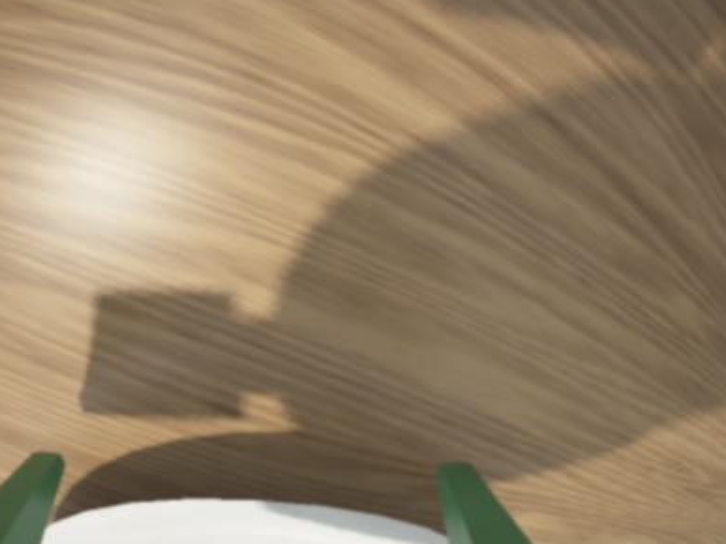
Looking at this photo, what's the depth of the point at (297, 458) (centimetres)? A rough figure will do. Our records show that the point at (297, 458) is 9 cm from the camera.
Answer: 9 cm
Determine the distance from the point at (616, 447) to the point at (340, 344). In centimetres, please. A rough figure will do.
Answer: 8 cm
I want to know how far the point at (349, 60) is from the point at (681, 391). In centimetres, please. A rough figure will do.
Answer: 11 cm
